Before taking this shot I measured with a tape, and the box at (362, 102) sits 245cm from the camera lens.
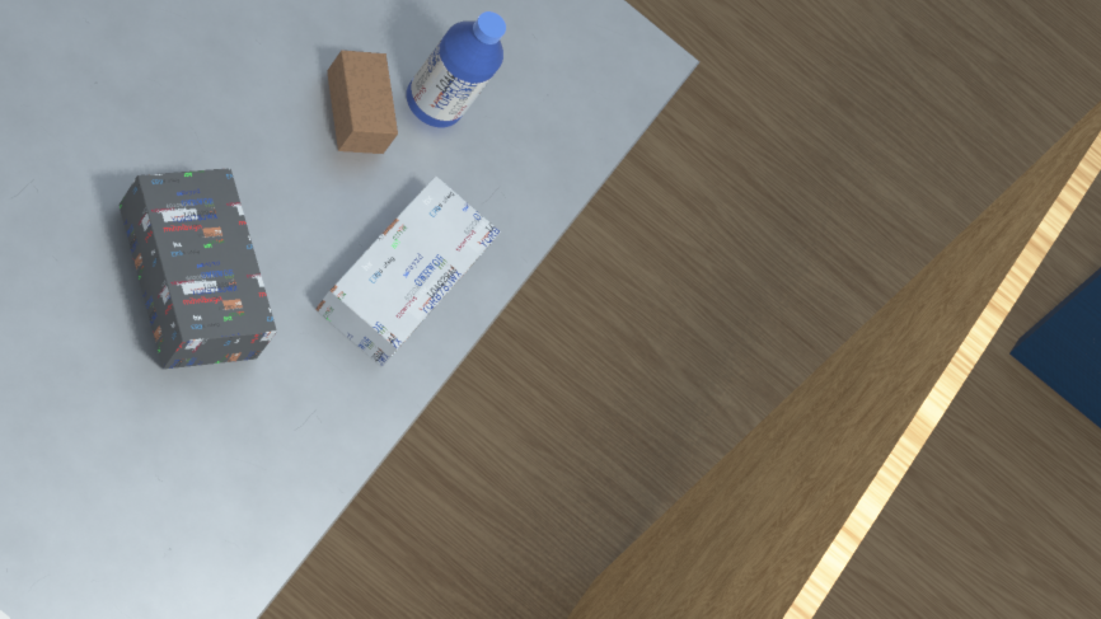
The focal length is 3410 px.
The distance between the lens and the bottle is 245cm.
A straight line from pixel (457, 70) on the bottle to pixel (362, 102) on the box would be 7cm long.
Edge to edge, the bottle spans 4cm.
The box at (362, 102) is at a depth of 245cm.
